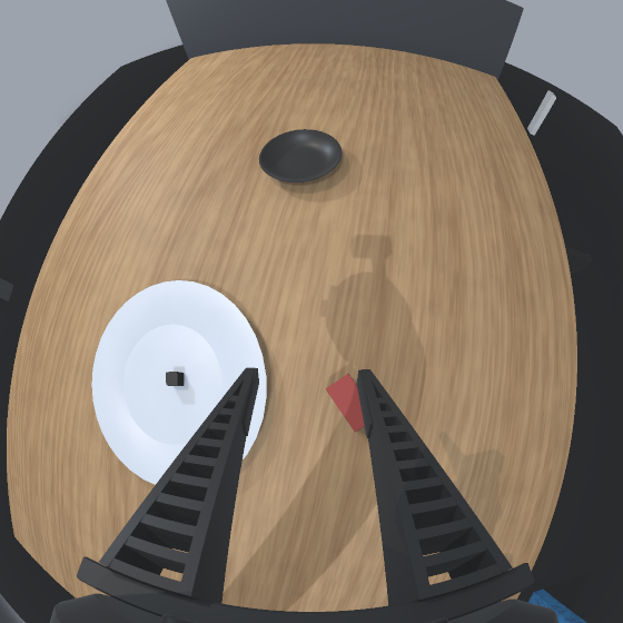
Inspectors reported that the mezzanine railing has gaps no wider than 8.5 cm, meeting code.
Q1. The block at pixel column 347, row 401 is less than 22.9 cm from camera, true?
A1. Nope

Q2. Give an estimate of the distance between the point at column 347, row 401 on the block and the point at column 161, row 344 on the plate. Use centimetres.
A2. Approx. 24.4 cm

